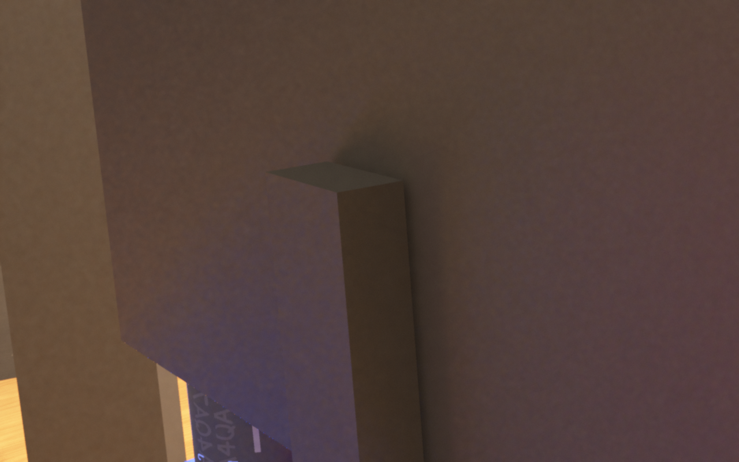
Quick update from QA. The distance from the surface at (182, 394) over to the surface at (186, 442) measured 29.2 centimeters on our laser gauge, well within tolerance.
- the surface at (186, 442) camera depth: 281.9 centimeters
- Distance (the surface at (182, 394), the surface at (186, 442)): 29.2 centimeters
